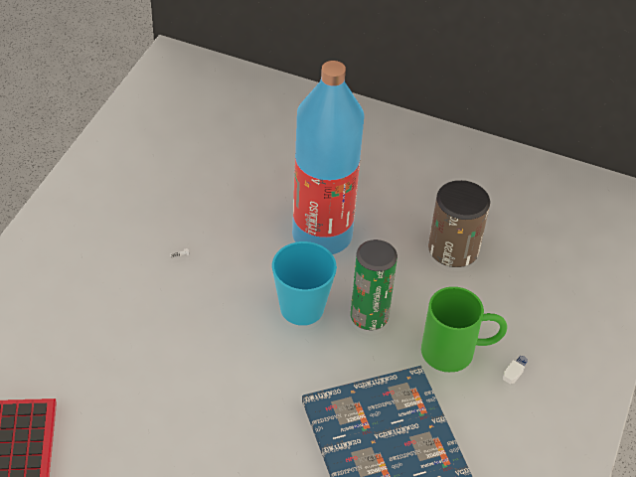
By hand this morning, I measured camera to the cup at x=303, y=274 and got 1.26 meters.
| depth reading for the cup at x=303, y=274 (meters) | 1.26 |
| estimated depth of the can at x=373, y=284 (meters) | 1.19 |
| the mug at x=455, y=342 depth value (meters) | 1.18 |
